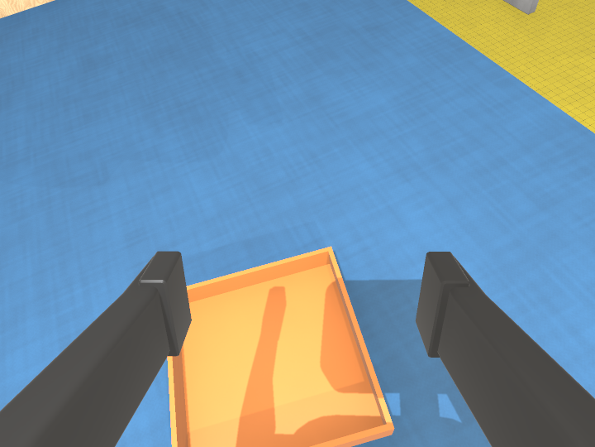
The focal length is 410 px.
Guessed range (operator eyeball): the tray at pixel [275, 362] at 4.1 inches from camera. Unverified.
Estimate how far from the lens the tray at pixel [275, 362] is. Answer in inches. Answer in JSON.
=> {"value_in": 8.6}
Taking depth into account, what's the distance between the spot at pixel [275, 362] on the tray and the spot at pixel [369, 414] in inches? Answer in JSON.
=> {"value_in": 2.1}
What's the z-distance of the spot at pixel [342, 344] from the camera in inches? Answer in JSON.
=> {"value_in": 8.7}
